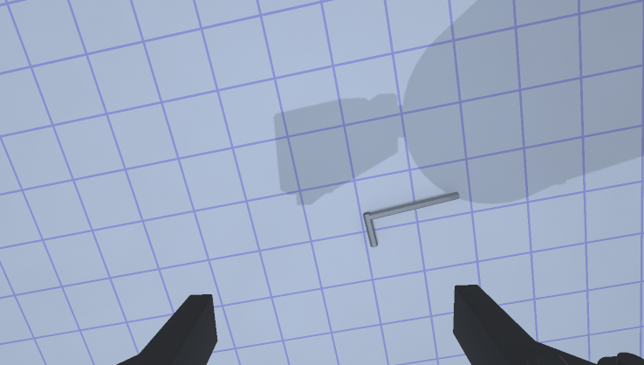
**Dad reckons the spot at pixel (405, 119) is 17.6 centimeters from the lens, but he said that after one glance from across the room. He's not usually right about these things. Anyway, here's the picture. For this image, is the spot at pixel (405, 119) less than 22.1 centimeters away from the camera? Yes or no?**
Yes.

